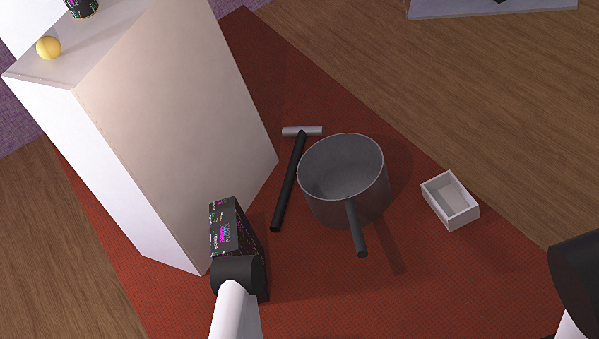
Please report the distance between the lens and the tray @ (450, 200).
58.8 in
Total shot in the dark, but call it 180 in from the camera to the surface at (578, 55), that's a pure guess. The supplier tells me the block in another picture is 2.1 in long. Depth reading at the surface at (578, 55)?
115.9 in
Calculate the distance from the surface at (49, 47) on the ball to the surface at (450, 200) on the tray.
34.8 in
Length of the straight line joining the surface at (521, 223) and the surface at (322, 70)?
41.2 in
